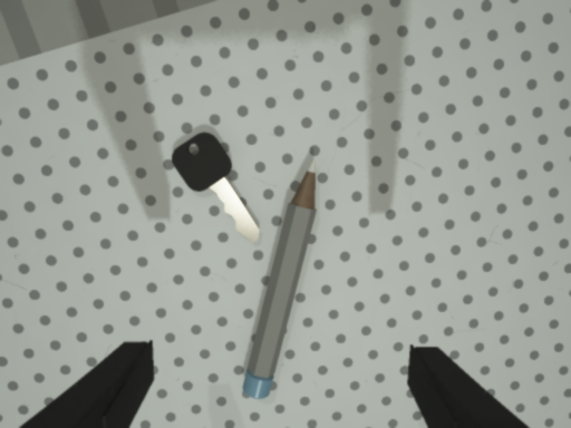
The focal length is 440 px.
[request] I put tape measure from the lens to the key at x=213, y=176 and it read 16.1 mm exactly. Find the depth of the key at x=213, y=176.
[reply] Roughly 16.1 cm. The 16.1 mm figure must have the wrong number or unit.
